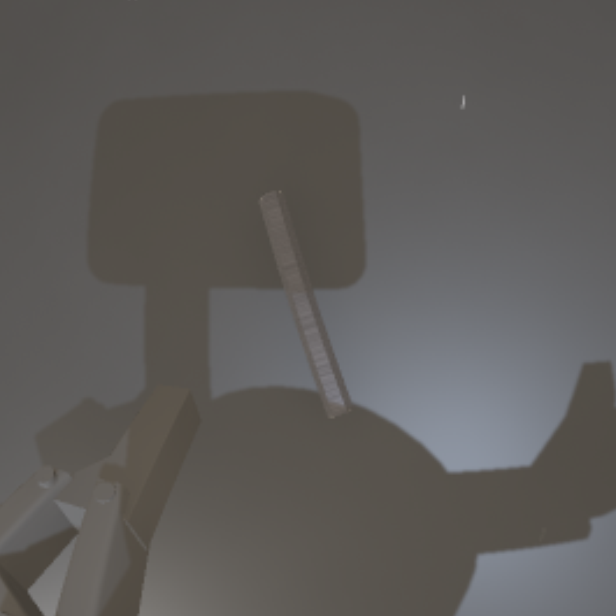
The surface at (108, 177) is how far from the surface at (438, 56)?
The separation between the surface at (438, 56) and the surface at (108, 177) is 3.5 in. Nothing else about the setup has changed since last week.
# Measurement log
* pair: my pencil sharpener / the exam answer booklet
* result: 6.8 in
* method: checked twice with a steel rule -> 3.5 in
